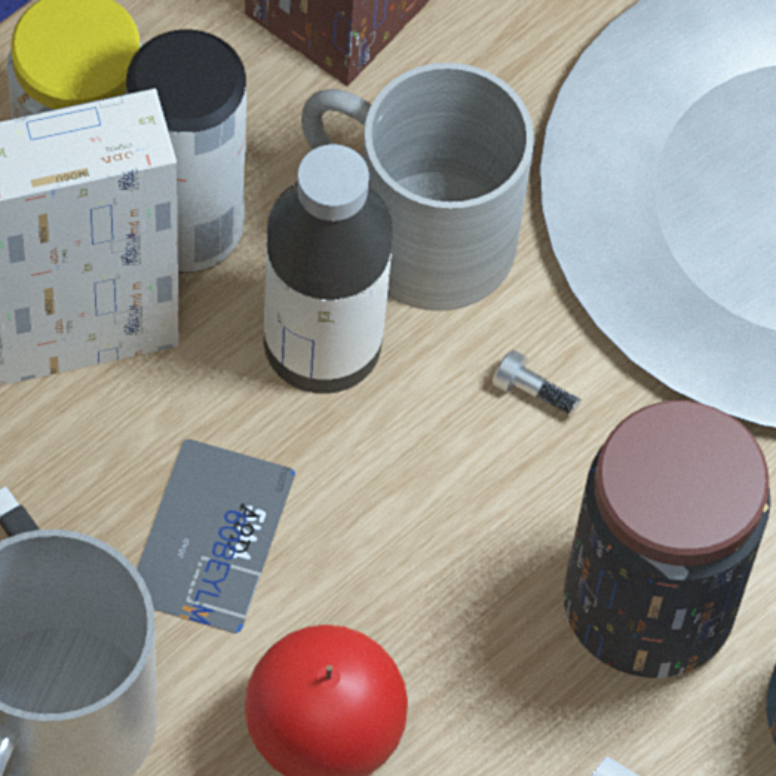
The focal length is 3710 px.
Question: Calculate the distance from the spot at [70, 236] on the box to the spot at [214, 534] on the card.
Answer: 0.16 m

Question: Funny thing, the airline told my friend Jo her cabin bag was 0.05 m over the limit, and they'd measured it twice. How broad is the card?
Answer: 0.05 m

